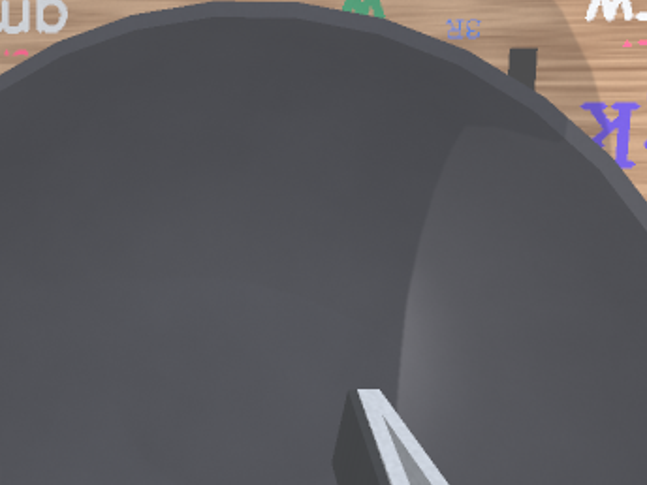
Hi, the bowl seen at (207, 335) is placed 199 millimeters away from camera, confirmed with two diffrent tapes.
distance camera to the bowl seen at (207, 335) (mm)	199
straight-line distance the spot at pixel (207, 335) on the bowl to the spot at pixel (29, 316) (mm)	52
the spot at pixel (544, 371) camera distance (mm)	183
